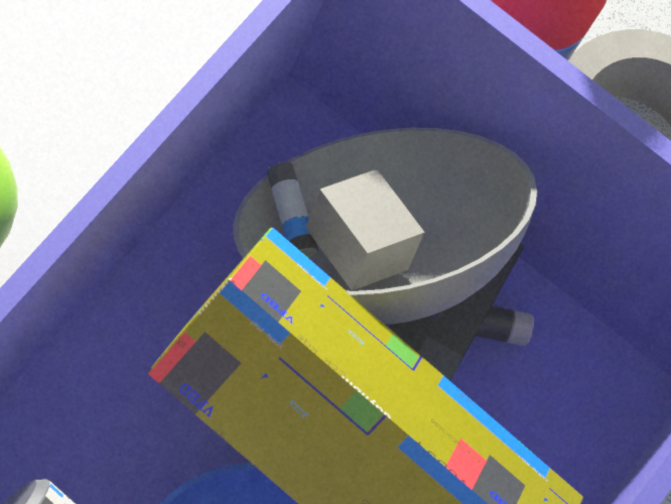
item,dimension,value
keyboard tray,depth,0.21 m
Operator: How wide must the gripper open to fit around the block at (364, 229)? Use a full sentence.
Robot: The span of the block at (364, 229) from edge to edge is 0.05 m.
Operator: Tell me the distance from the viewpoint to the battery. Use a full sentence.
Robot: The battery has a depth from the camera of 1.47 m.
